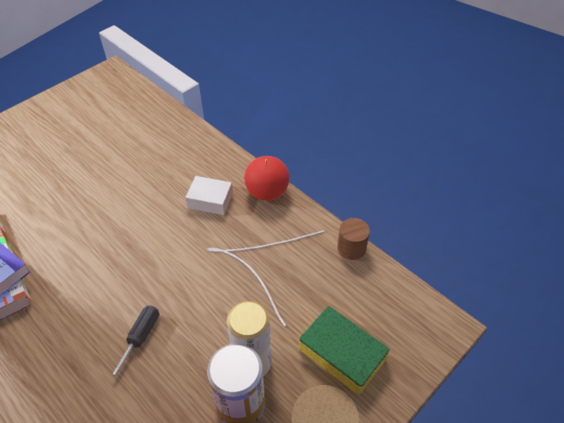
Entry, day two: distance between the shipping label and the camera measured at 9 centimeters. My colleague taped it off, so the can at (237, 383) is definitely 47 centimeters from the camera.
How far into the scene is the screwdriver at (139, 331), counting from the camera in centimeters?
58.1
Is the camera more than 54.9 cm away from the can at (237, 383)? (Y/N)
N
